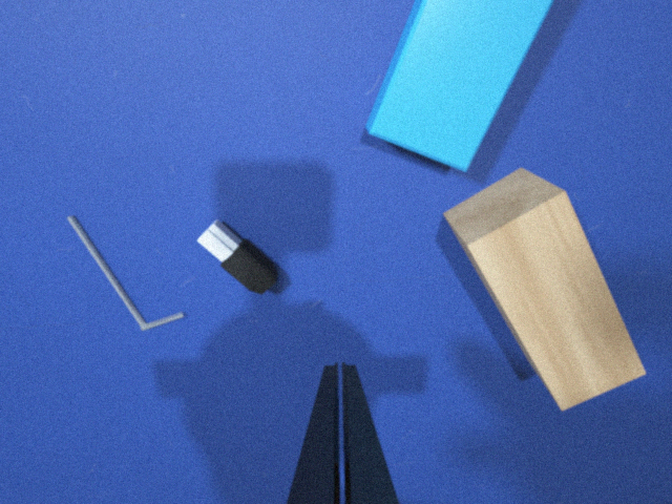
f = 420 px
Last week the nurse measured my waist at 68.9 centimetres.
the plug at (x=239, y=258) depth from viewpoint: 19 centimetres
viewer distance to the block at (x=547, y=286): 16.8 centimetres
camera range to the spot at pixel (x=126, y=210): 19.4 centimetres
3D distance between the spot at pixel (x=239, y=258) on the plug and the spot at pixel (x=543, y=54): 15.4 centimetres
